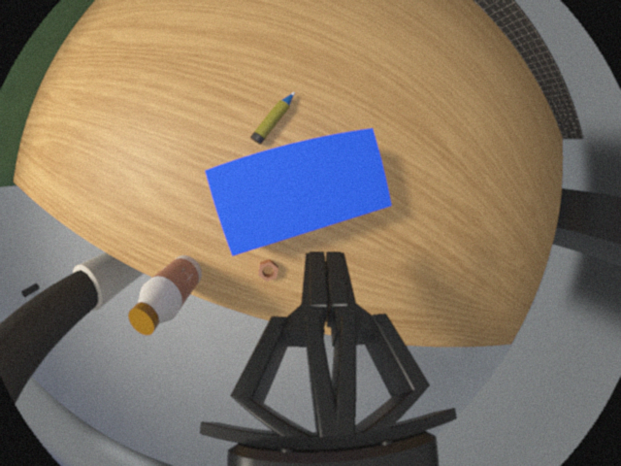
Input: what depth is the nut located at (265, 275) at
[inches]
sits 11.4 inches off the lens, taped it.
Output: 11.4 inches
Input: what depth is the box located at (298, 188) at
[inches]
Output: 8.3 inches
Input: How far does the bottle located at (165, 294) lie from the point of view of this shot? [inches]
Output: 6.8 inches
